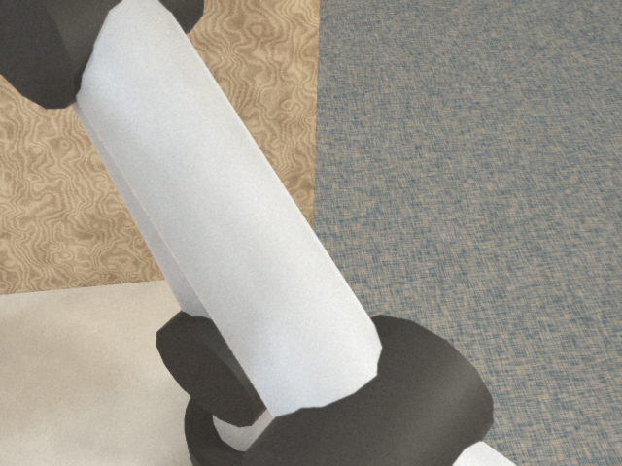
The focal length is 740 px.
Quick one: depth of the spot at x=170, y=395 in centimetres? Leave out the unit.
58.9
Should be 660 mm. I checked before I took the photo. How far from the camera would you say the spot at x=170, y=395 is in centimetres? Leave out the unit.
66
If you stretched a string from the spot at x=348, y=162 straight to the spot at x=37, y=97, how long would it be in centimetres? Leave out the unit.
186
